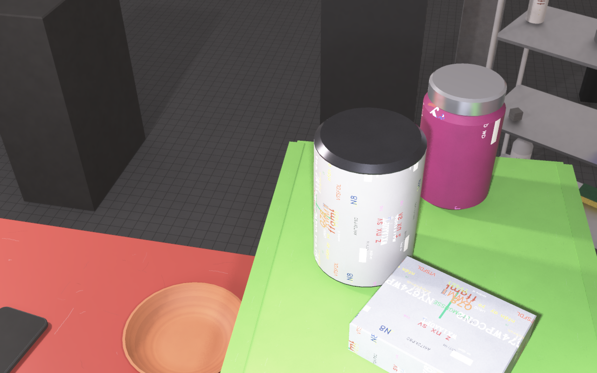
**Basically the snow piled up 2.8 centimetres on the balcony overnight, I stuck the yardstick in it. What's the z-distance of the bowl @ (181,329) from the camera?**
81.4 centimetres

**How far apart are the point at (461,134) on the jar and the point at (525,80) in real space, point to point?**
262.2 centimetres

